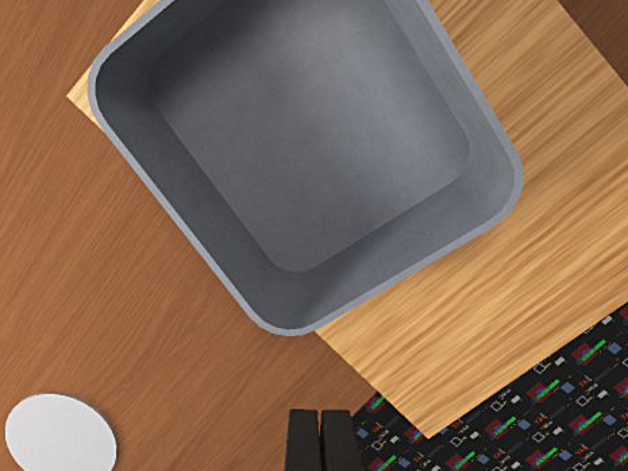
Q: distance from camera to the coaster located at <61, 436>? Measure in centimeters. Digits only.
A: 43.8
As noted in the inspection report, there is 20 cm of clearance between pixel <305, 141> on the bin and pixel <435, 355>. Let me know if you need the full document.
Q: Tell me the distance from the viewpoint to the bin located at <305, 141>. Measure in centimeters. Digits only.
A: 37.2
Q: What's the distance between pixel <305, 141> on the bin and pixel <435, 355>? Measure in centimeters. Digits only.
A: 20
